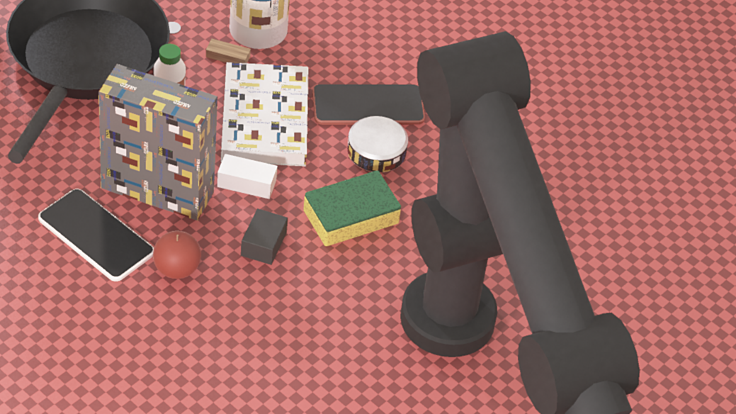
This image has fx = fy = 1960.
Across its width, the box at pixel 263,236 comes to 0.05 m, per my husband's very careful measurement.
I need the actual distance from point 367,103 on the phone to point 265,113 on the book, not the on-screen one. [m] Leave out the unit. 0.15
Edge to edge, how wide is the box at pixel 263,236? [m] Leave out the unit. 0.05
